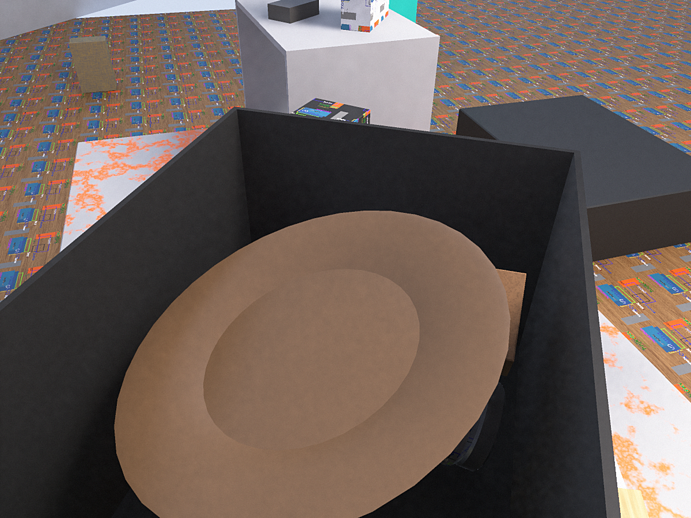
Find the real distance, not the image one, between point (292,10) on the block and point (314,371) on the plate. 56.9 cm
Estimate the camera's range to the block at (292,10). 73 cm
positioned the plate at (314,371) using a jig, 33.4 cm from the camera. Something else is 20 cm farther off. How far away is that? 53.4 cm
